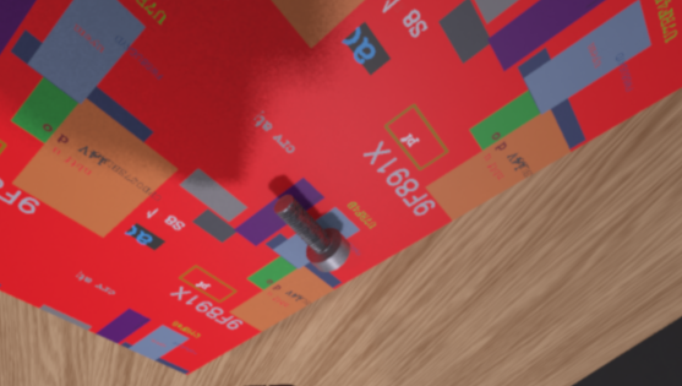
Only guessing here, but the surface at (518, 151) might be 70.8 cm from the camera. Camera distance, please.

15.2 cm.

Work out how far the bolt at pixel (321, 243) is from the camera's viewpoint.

14.6 cm.

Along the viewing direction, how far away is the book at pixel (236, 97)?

12 cm.

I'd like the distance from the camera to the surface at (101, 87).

11 cm.

